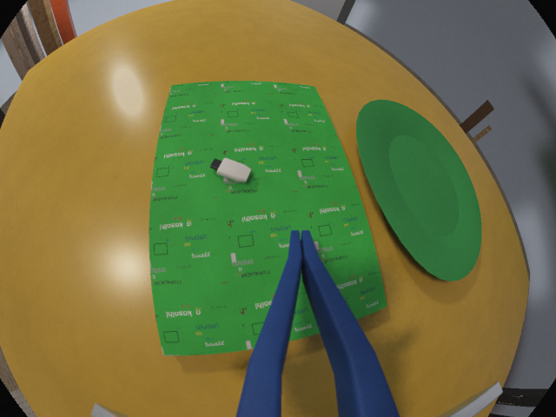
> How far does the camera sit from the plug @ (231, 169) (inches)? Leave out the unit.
5.4
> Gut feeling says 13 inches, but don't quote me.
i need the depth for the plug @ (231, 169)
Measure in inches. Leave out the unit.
5.4
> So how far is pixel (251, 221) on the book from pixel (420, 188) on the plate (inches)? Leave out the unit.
7.7
